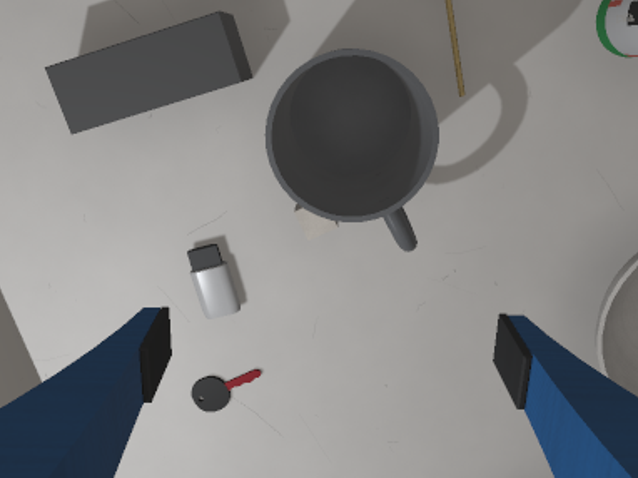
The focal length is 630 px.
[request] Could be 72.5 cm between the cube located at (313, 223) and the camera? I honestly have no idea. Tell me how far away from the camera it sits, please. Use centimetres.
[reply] 40.9
